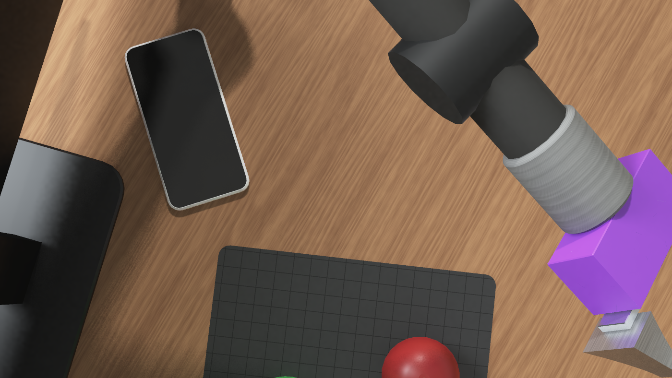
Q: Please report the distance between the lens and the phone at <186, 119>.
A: 34.3 in
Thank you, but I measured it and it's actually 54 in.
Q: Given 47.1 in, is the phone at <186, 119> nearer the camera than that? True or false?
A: False
